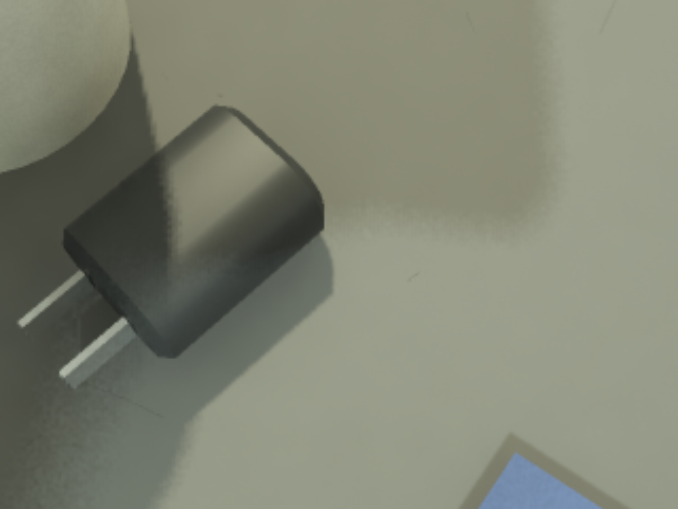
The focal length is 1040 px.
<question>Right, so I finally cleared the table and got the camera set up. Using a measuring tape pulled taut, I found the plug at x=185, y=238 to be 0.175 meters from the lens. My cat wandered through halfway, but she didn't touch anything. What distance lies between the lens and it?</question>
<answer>0.175 meters.</answer>
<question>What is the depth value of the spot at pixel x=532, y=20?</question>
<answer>0.214 meters.</answer>
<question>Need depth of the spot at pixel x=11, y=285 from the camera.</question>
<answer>0.197 meters.</answer>
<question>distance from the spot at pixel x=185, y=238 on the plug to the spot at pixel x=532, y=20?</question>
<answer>0.088 meters.</answer>
